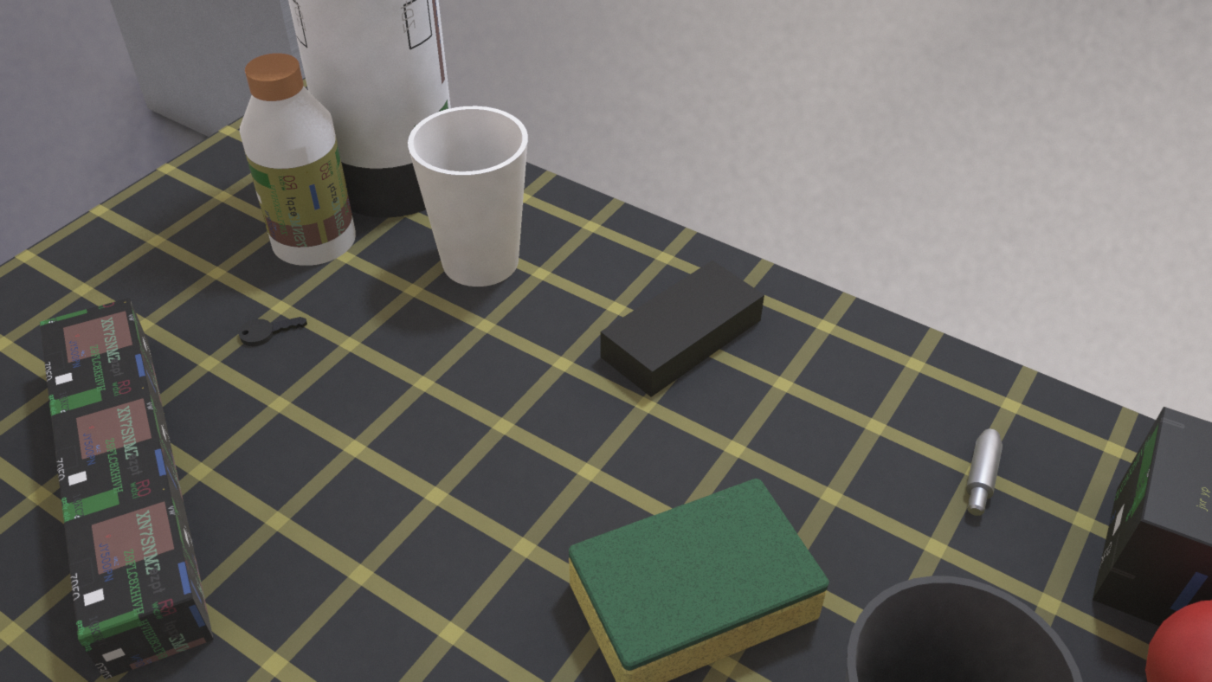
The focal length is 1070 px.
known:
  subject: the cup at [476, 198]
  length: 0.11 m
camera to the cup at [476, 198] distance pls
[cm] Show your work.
Physical size = 11.0 cm (your figure)
Edge pixels: (458, 108), (507, 277)
Apparent size = sqrt((507 - 458)**2 + (277 - 108)**2) = 176 px
Depth = focal length * physical size / apparent size = 1070 * 11.0 / 176 = 66.9 cm
